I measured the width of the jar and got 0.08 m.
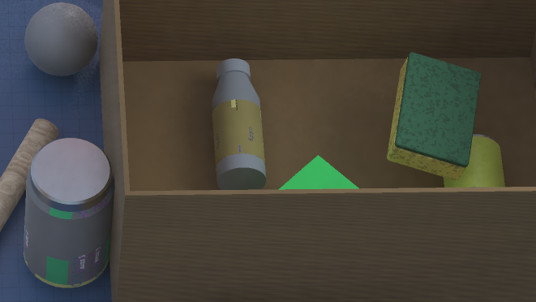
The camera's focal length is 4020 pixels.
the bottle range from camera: 3.8 m
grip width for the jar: 0.08 m
